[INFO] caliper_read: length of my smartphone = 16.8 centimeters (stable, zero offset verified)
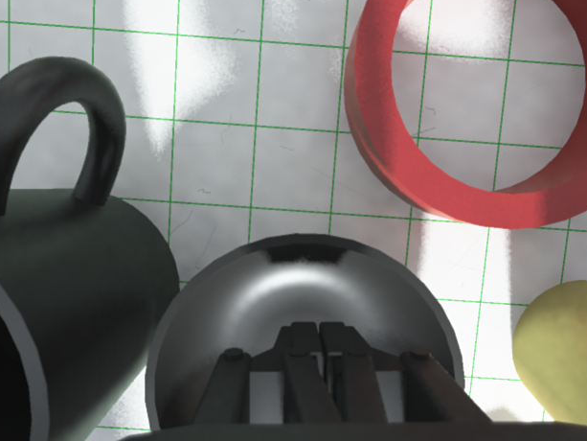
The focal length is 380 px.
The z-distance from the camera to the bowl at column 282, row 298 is 13.6 centimeters.
